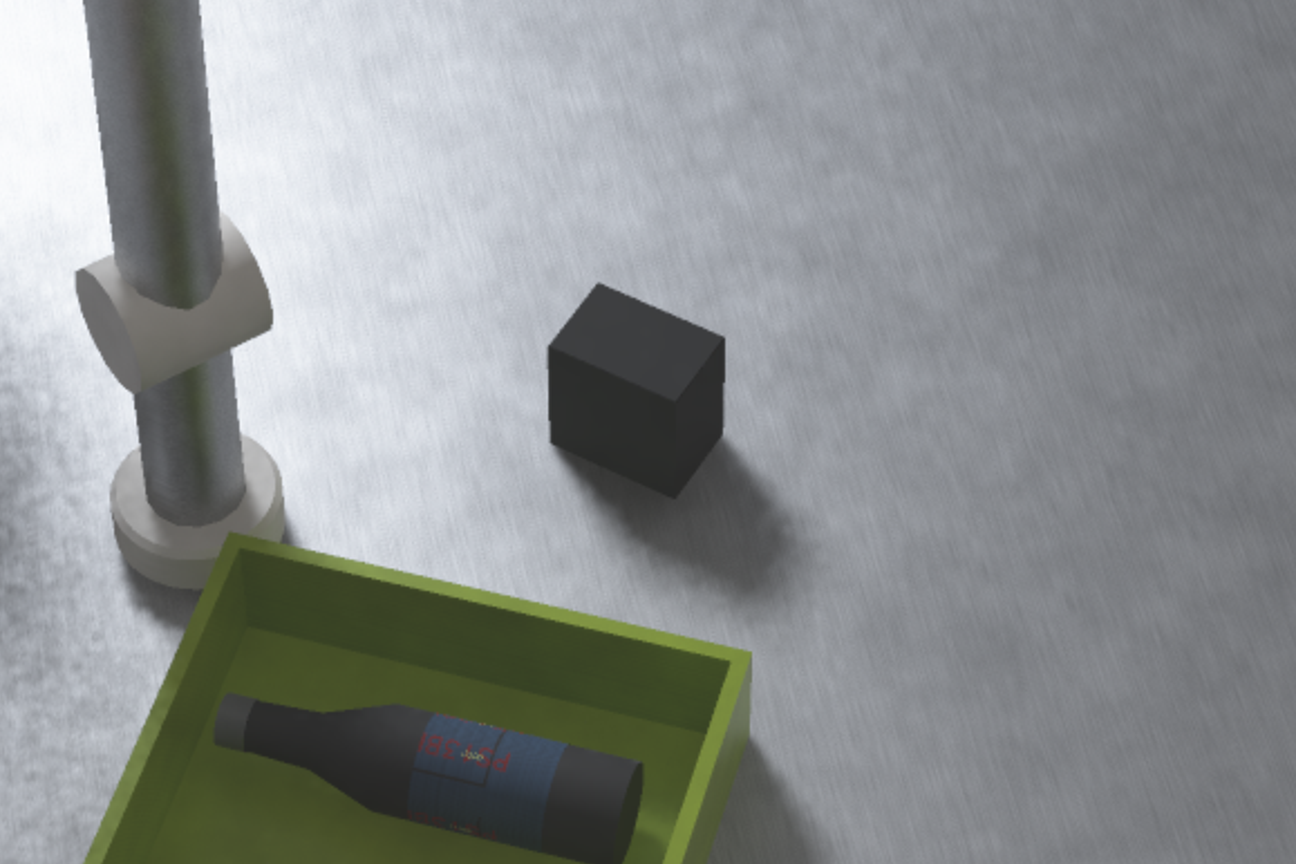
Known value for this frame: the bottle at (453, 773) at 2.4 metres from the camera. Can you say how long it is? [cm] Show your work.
Depth = 240.0 cm (your figure)
Edges: (218, 717), (636, 818)
Apparent span = sqrt((636 - 218)^2 + (818 - 717)^2) = 430 px
Focal length ≈ 4480 px
True span = depth * apparent span / focal length = 240.0 * 430 / 4480 = 23.0 cm
